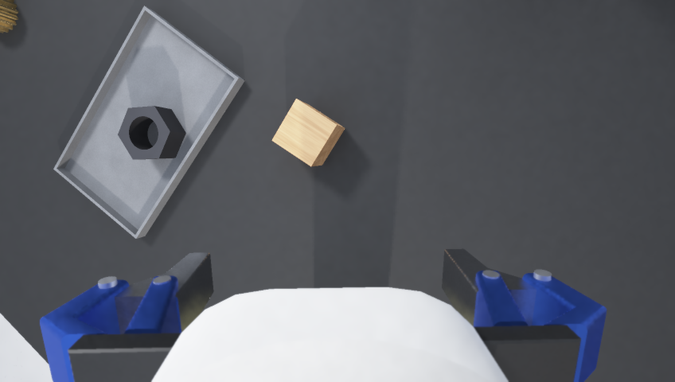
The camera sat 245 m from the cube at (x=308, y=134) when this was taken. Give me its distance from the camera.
It looks closer to 245 millimetres, so I'd double-check that 245 m.
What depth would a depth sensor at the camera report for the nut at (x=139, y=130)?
~290 millimetres
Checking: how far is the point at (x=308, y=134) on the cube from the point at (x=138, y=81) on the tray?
~157 millimetres
